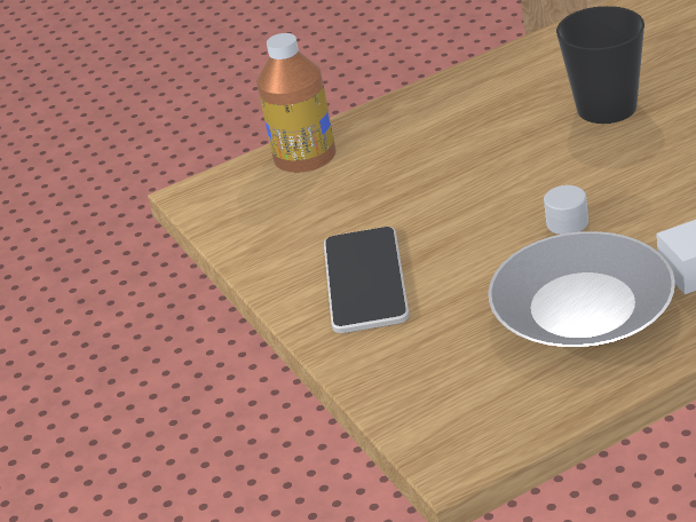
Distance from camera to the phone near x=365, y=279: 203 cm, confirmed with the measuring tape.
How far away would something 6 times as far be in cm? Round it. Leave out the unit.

1218

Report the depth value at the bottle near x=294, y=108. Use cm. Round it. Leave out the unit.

220

